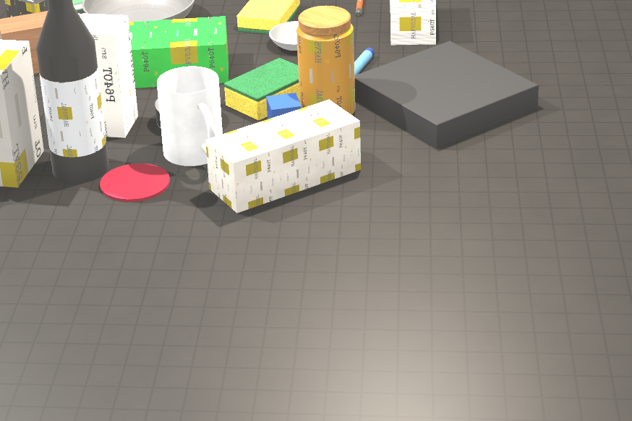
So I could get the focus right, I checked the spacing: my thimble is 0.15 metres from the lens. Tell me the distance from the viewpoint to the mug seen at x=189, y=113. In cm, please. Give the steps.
Real size ~ 13.5 cm
Endpoints: (186, 66), (193, 165)
Size in pixels = sqrt((193 - 186)**2 + (165 - 66)**2) = 99 px
Focal length ~ 1500 px
Depth = focal length * real size / size in pixels = 1500 * 13.5 / 99 = 204.5 cm
